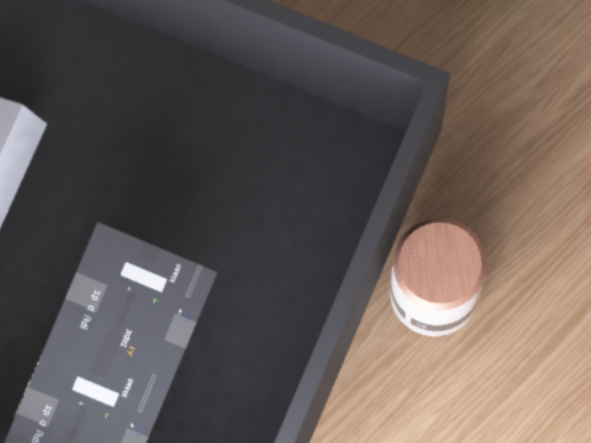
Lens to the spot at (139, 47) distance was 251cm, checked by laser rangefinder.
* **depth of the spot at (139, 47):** 251cm.
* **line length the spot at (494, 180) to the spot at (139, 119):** 32cm.
